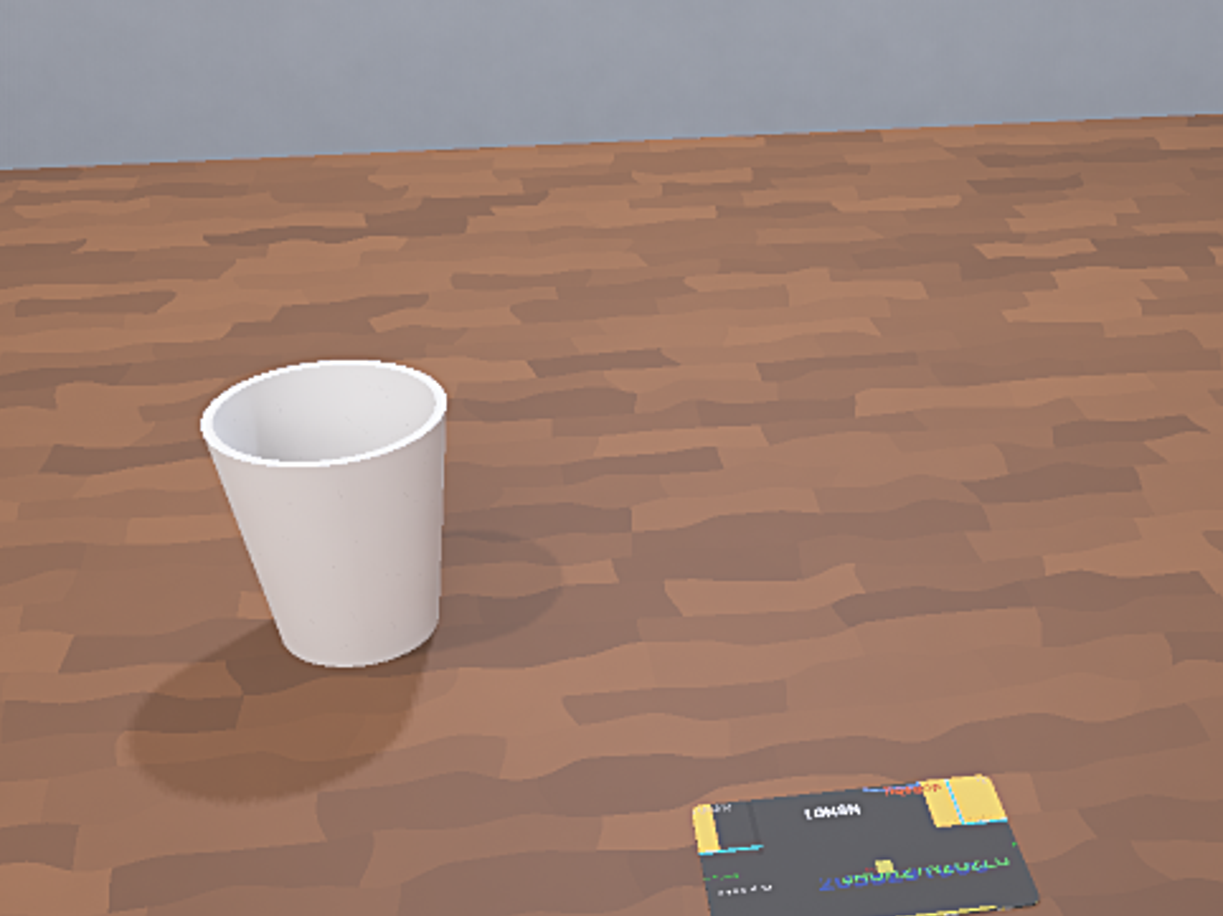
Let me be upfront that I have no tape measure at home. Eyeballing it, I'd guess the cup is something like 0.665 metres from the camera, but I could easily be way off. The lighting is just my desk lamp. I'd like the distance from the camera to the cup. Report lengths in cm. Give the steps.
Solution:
Actual size ~ 9.5 cm
Edges: (323, 364), (323, 663)
Size in pixels = 663 - 364 = 299 px
Focal length ~ 1670 px
Distance = focal length * actual size / size in pixels = 1670 * 9.5 / 299 = 53.1 cm
